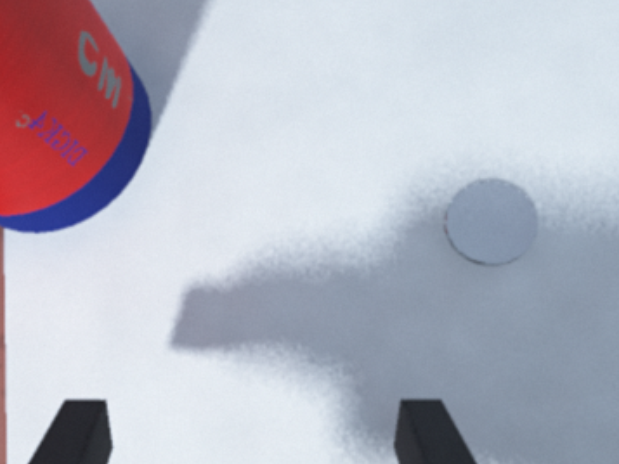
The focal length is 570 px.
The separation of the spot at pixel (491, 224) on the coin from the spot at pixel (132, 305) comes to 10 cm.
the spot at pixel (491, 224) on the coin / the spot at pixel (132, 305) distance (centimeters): 10
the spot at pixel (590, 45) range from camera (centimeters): 17
